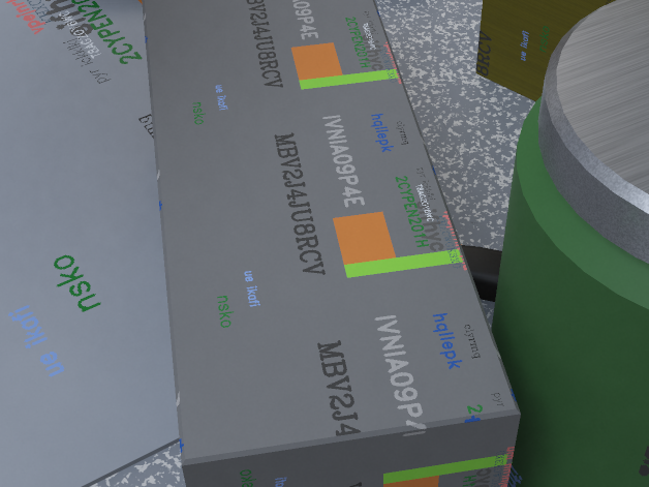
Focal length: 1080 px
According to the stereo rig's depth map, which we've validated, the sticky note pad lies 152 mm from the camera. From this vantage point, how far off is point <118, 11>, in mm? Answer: 432
